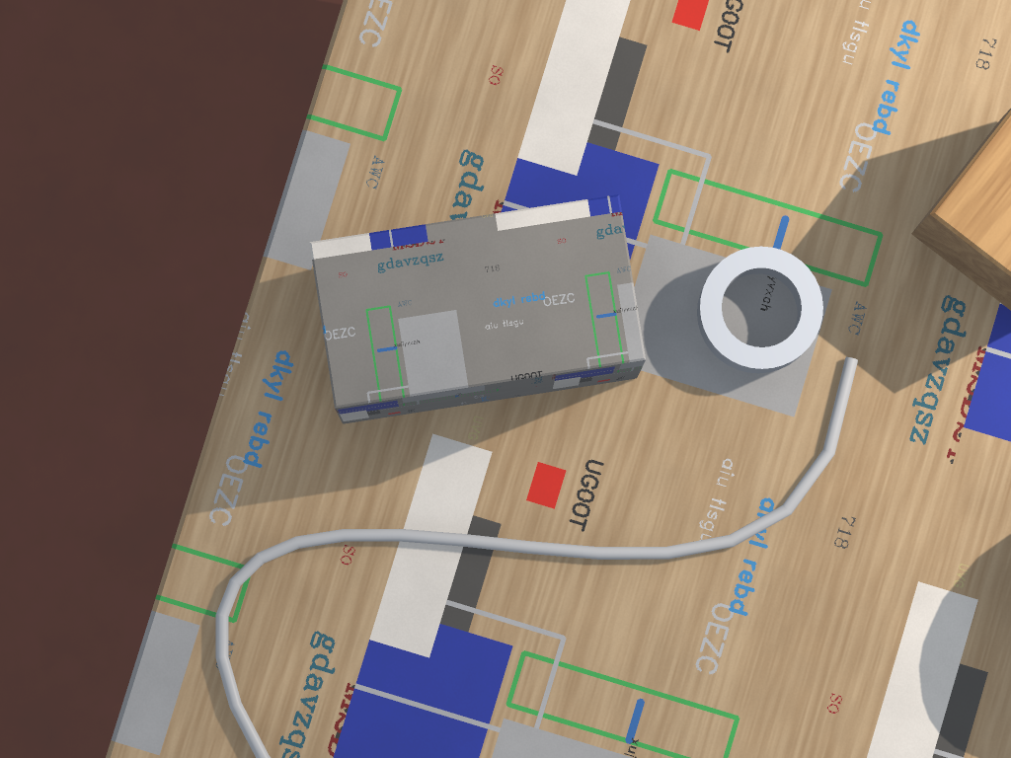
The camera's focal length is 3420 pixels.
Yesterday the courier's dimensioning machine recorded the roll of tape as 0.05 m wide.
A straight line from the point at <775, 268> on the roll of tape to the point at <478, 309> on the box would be 0.13 m long.
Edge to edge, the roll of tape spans 0.05 m.
